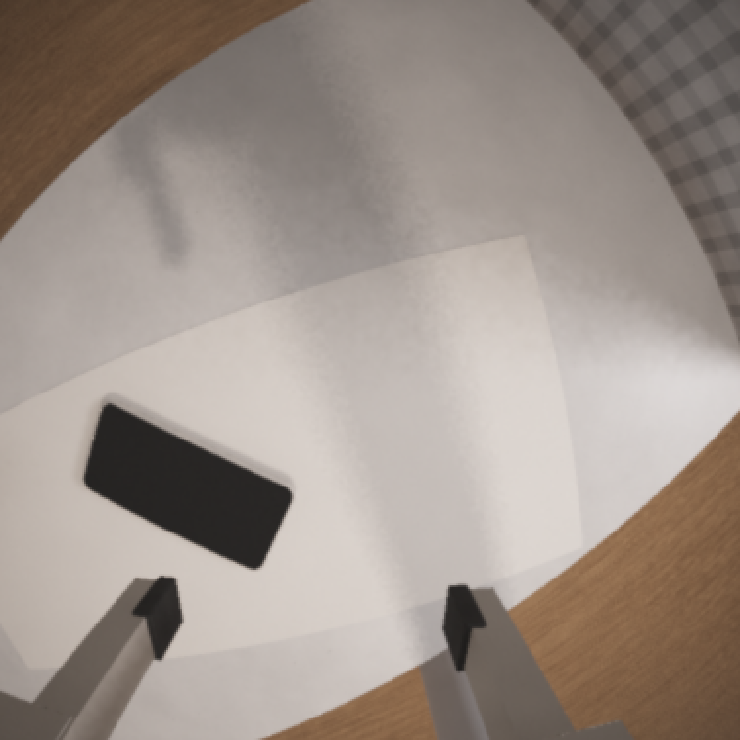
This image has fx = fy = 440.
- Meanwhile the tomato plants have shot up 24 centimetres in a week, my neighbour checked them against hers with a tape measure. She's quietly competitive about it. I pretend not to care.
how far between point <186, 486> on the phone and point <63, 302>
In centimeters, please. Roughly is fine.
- 17 centimetres
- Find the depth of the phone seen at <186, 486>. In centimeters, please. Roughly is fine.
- 28 centimetres
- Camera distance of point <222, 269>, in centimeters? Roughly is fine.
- 28 centimetres
